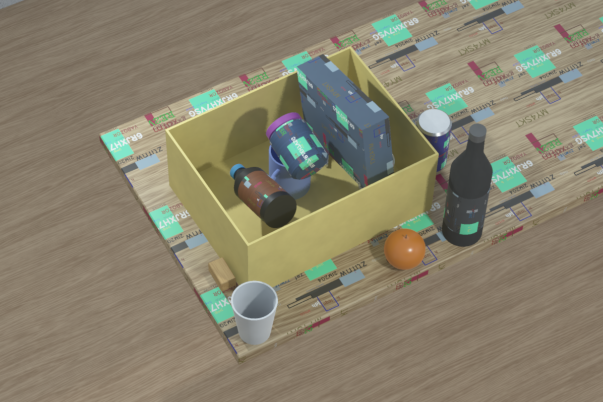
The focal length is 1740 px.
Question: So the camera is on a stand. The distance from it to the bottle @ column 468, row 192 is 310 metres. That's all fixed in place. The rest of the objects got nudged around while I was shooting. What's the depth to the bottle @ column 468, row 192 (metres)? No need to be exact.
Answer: 310 metres can't be right. It looks like about 3.1 metres.

